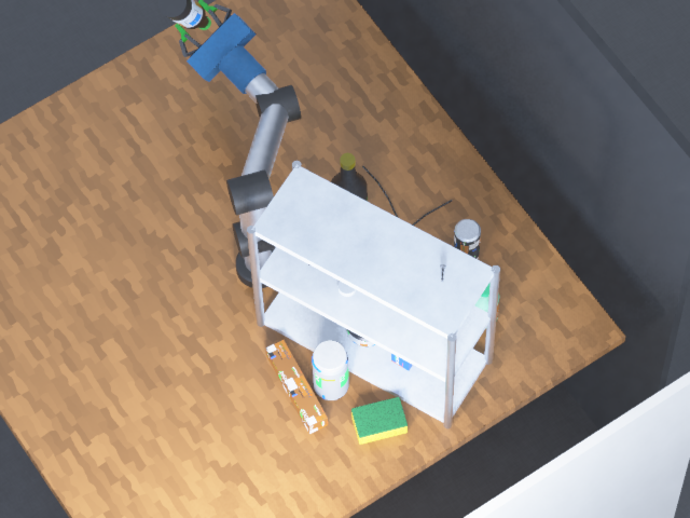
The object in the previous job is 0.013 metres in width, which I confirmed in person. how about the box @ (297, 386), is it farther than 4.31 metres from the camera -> yep
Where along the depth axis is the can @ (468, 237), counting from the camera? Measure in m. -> roughly 5.3 metres
